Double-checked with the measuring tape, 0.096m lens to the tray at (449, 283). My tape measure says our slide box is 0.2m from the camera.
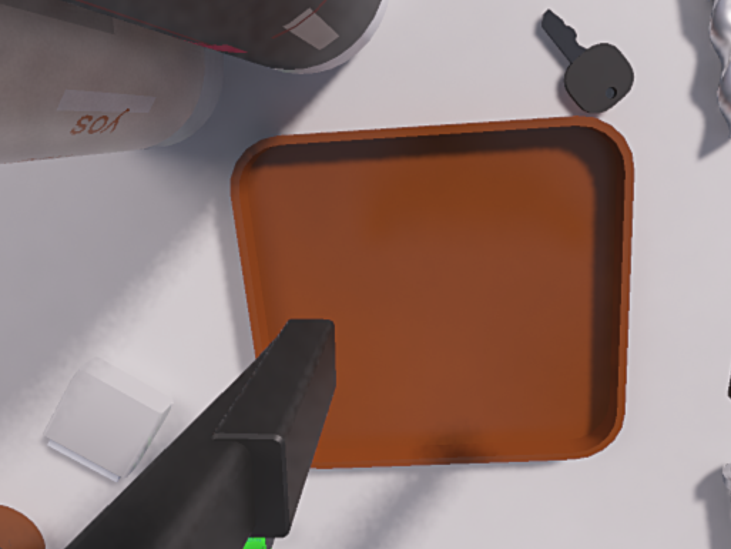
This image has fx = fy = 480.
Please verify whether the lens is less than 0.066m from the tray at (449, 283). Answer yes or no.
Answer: No
